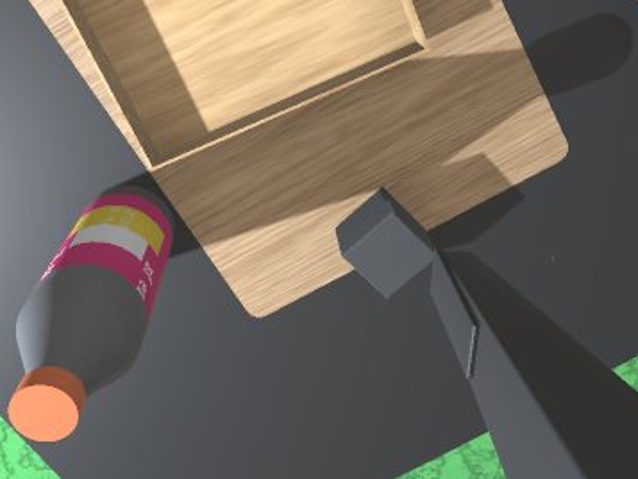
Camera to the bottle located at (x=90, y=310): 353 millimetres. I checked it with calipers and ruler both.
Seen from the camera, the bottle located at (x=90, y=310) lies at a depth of 353 millimetres.
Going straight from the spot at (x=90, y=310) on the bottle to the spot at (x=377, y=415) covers 319 millimetres.
